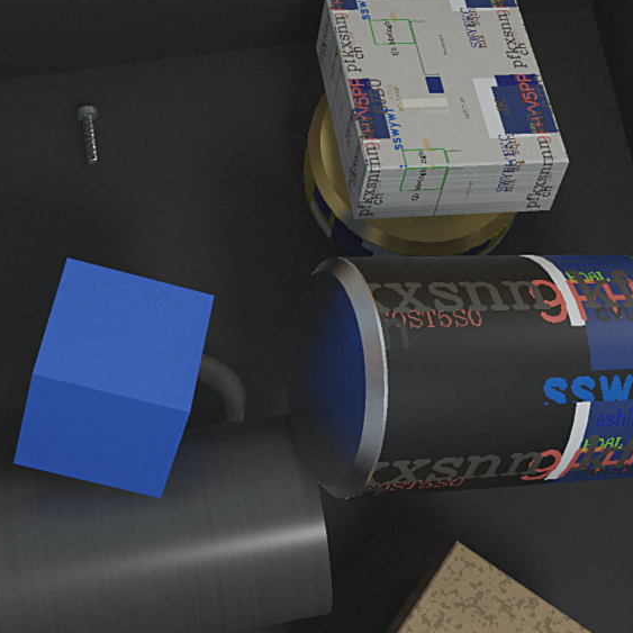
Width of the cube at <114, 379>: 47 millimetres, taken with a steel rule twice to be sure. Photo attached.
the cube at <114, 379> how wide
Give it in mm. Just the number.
47

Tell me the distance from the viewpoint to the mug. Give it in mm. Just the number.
487

